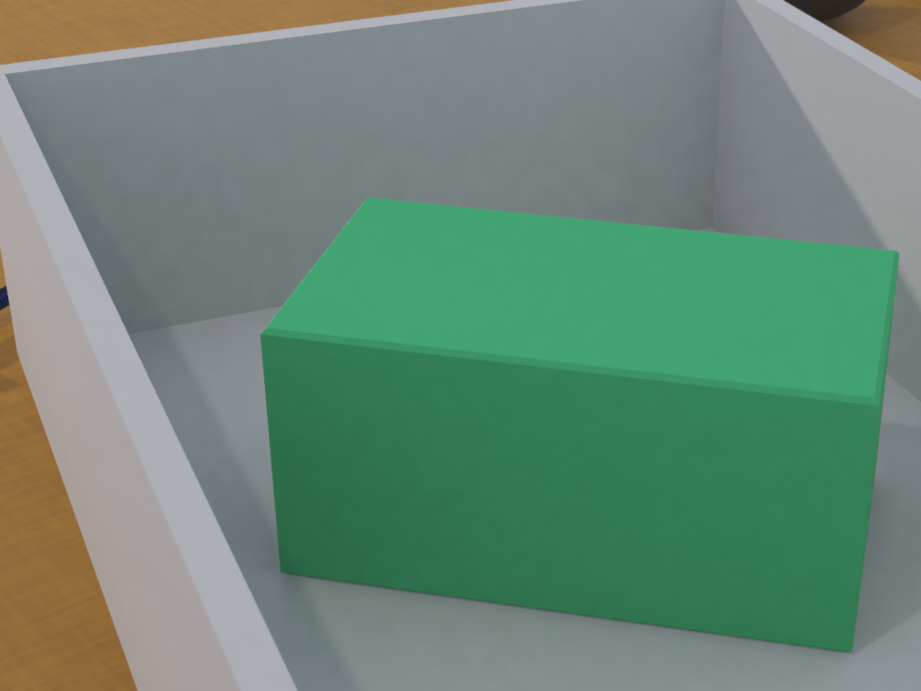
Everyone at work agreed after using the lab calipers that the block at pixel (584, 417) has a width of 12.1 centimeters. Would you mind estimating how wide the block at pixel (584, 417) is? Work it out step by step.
Real size = 12.1 cm (from the question)
So the width is 12.1 cm.
